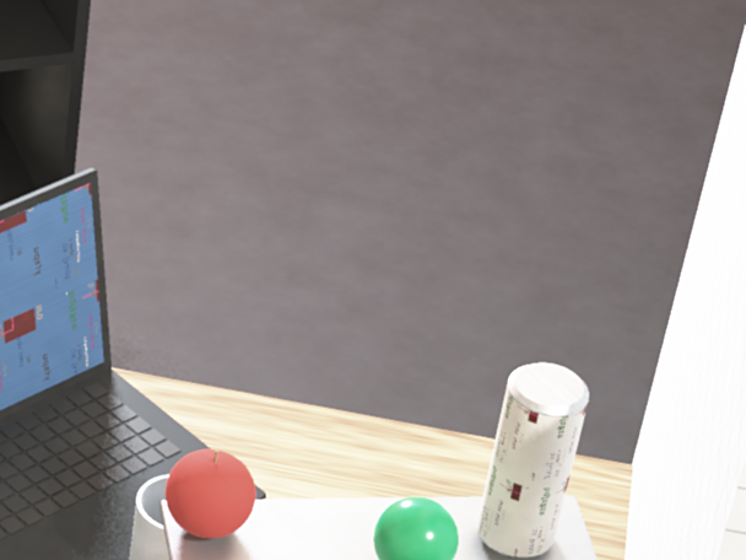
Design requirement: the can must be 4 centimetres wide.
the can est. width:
5 centimetres
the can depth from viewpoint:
199 centimetres
